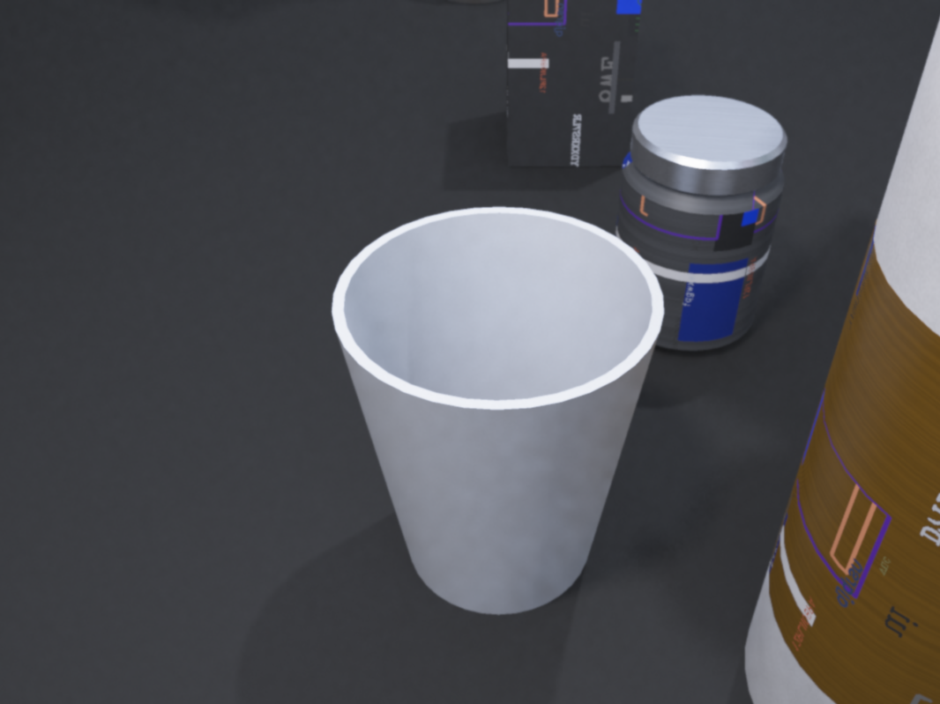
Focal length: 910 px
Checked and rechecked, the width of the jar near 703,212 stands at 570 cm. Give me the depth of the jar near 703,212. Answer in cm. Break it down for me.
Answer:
570 cm can't be right, so I'll go by the picture.
Physical size ≈ 6.3 cm
Opposite edges: (618, 206), (771, 240)
Size in the image = √((771 − 618)² + (240 − 206)²) = 157 px
Distance from the camera = focal length × physical size ÷ size in the image = 910 × 6.3 ÷ 157 = 36.5 cm
